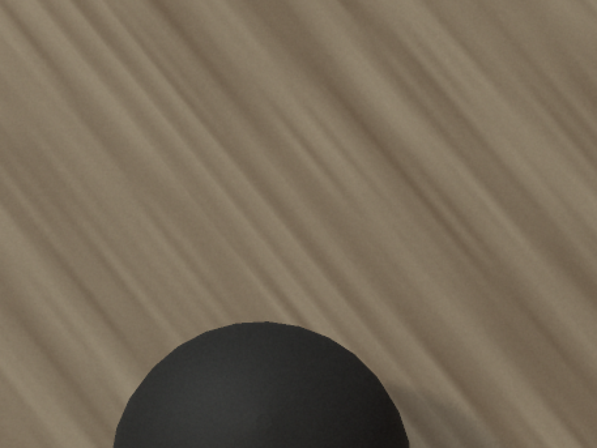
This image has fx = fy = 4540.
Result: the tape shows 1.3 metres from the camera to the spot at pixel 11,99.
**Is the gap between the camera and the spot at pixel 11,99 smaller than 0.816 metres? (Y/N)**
N

